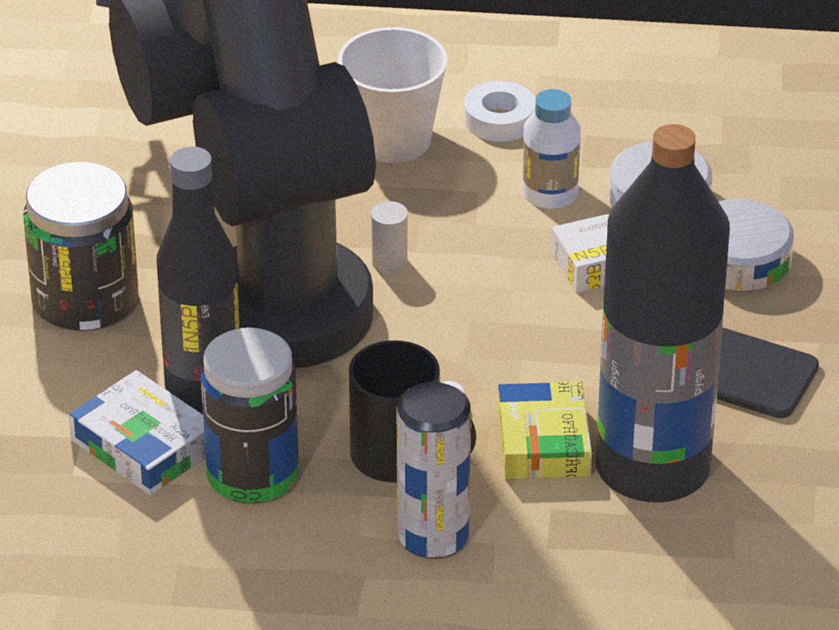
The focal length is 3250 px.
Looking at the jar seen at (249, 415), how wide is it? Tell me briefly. 0.2 feet
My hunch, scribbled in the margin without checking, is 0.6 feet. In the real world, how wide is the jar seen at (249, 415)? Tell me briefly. Around 0.2 feet, I'd say.
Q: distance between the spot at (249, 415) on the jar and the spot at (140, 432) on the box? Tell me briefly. Around 0.4 feet.
